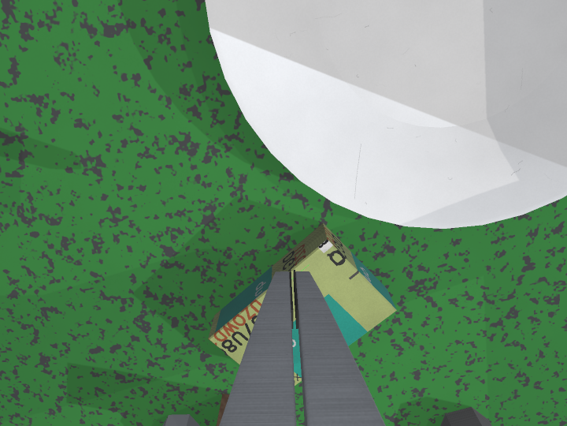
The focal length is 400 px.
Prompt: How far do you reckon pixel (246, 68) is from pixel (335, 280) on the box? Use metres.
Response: 0.117 meters.

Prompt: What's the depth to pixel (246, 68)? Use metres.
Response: 0.183 meters.

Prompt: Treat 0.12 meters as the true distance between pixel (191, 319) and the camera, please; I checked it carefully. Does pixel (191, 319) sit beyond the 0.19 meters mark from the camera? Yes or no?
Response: No.

